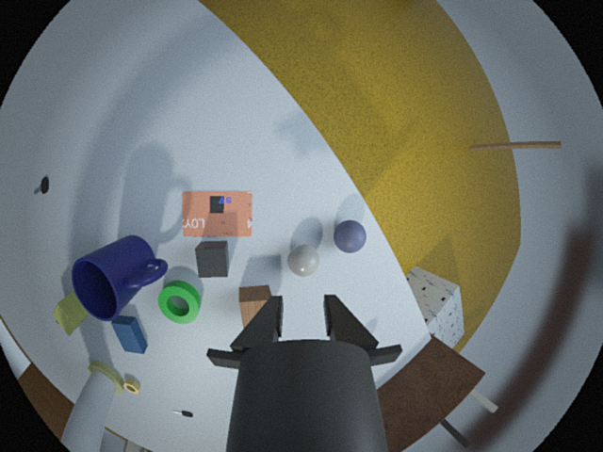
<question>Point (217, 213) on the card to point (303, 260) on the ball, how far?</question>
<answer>11.4 cm</answer>
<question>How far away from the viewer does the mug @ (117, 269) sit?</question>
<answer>12.5 cm</answer>
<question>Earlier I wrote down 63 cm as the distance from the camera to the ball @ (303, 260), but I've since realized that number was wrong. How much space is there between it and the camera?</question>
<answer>22.1 cm</answer>
